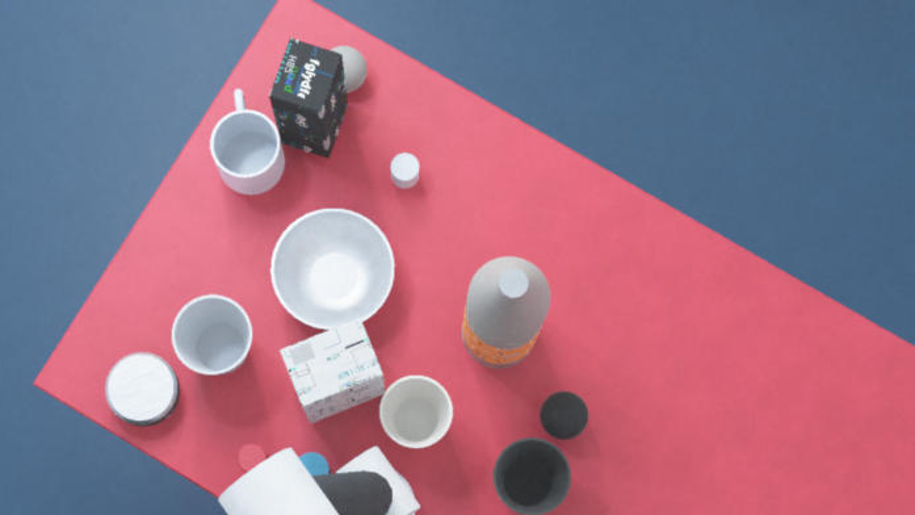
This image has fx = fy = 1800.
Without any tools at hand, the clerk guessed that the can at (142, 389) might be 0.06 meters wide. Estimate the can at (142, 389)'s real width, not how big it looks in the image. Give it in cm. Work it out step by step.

Distance from the camera ≈ 210.9 cm
Edge pixels: (116, 363), (168, 415)
Apparent span = √((168 − 116)² + (415 − 363)²) = 74 px
Physical span = distance from the camera × apparent span ÷ focal length = 210.9 × 74 ÷ 1800 = 8.7 cm
